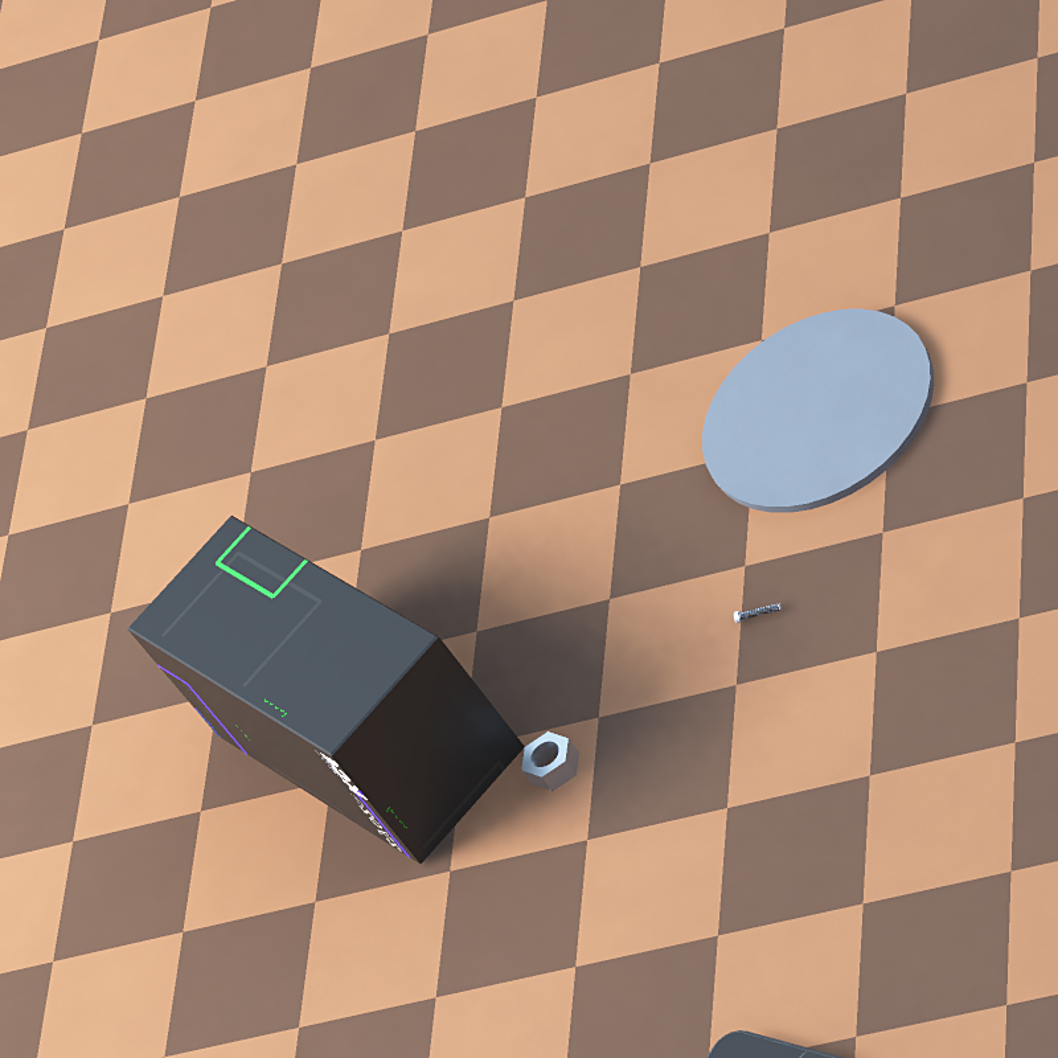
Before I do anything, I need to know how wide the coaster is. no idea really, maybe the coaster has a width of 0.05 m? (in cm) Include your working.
Distance ≈ 223.8 cm
Edge pixels: (712, 474), (925, 346)
Span in the image = sqrt((925 - 712)^2 + (474 - 346)^2) = 249 px
Focal length ≈ 5550 px
Physical span = distance * span in the image / focal length = 223.8 * 249 / 5550 = 10.0 cm
